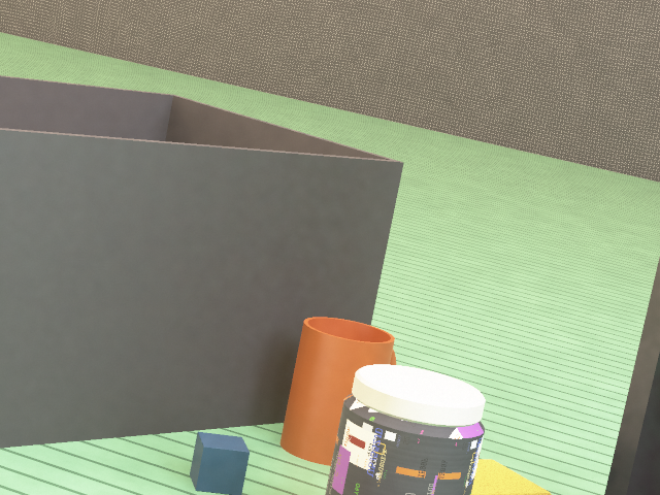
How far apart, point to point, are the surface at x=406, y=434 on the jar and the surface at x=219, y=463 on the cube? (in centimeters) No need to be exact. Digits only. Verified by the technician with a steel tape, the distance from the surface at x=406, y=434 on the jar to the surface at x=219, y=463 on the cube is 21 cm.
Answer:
21
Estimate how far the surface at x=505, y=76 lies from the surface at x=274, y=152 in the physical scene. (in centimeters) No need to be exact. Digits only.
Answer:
352
